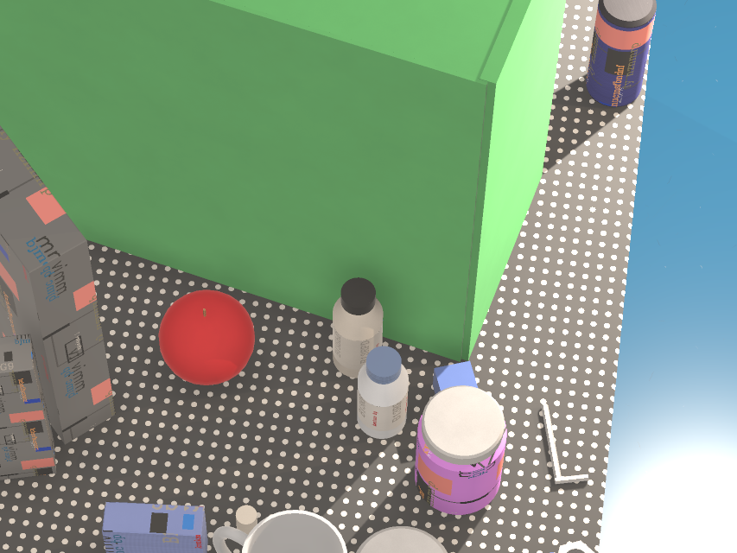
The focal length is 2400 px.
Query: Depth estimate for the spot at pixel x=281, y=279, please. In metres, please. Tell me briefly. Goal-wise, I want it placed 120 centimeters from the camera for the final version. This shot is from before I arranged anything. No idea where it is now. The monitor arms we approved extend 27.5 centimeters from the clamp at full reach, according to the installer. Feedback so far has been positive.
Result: Looks like 2.13m.
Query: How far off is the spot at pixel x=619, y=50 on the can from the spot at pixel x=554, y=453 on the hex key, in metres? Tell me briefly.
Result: Estimated: 0.39m.
